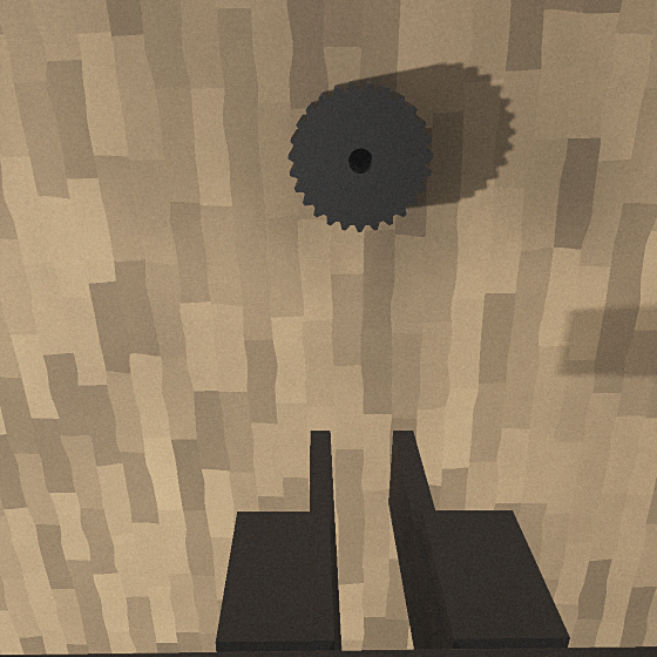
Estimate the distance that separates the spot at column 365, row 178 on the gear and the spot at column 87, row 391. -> 10.2 centimeters
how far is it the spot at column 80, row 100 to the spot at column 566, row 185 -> 11.9 centimeters
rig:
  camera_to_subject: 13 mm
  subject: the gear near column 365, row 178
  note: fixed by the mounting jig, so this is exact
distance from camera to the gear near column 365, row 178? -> It looks closer to 13.3 centimeters, so I'd double-check that 13 mm.
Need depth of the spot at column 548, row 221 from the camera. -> 15.4 centimeters
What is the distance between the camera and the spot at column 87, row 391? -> 17.6 centimeters
